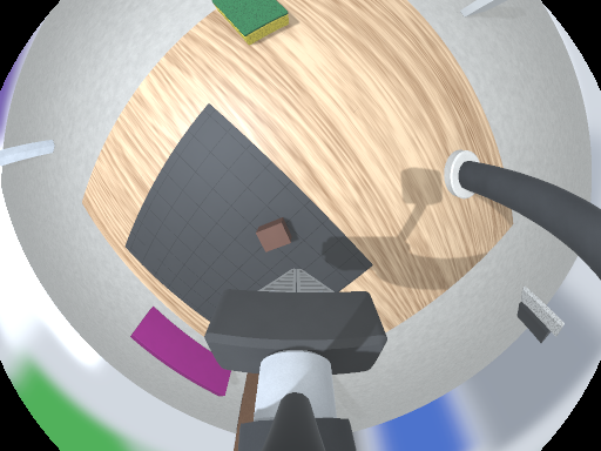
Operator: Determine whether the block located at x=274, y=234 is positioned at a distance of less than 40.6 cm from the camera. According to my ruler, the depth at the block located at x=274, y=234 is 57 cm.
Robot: No
